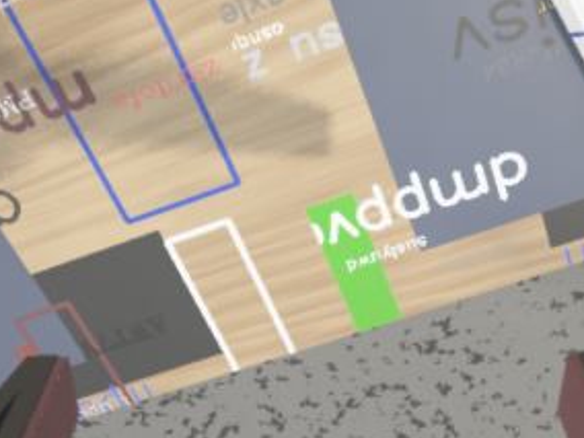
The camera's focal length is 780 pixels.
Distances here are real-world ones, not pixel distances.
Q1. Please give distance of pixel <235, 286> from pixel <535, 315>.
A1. Approximately 7.8cm

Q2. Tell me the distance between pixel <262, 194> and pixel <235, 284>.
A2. Approximately 2.6cm

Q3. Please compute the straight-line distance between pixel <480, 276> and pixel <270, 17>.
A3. Approximately 8.3cm

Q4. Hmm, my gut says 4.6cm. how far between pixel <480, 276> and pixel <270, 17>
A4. Approximately 8.3cm

